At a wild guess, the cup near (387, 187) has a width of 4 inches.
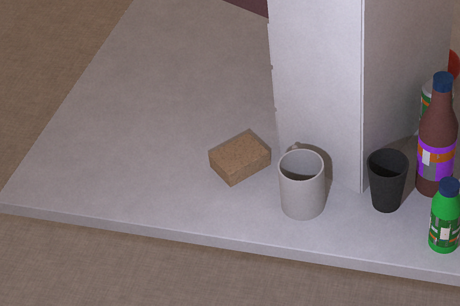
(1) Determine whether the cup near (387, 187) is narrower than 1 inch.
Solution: no
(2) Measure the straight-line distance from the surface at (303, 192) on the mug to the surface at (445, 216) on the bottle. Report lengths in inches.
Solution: approx. 9 inches
